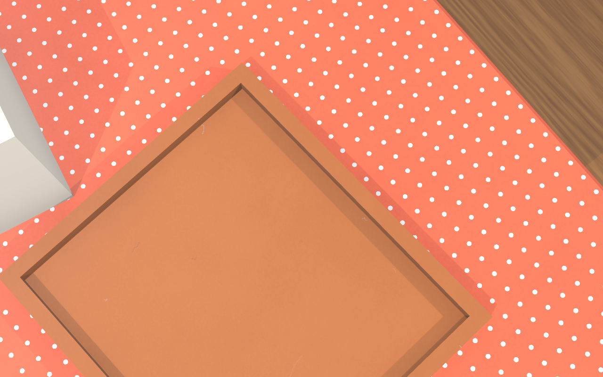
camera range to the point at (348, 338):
16.5 inches.
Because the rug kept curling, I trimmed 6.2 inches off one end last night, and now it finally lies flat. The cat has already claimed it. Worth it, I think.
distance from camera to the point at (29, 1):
18.2 inches.
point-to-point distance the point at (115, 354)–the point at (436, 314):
5.2 inches.
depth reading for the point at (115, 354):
16.5 inches.
